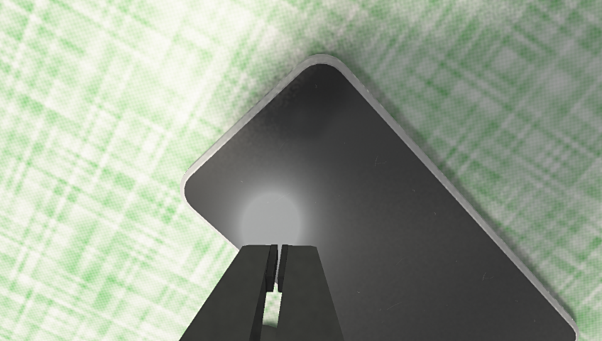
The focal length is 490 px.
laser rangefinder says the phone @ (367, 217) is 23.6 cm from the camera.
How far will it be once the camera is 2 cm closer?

Going by the figure you gave, it's 21.6 cm.

